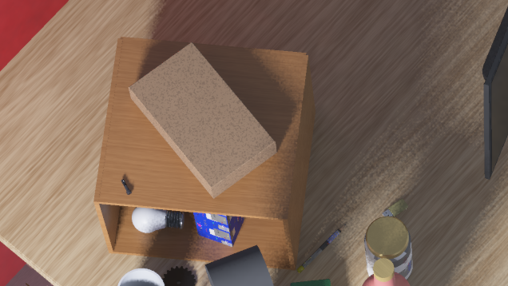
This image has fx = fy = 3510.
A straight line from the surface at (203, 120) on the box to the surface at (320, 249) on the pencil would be 0.3 m long.
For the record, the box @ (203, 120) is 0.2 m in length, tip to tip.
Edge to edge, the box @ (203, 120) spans 0.1 m.
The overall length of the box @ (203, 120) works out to 0.2 m.
